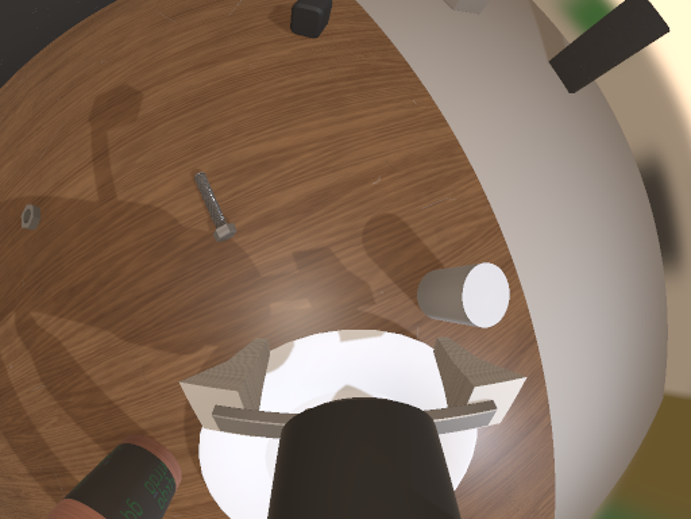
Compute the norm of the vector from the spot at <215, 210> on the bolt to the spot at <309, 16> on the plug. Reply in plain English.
Around 17.4 cm, point to point.

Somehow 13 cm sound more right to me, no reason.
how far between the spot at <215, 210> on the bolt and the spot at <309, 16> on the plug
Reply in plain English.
My estimate is 17.4 cm.

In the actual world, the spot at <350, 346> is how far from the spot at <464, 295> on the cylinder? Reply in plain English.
About 7 cm, straight-line.

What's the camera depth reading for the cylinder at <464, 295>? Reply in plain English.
Estimated at 13.1 cm.

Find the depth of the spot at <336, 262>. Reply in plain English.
Its depth is about 17.3 cm.

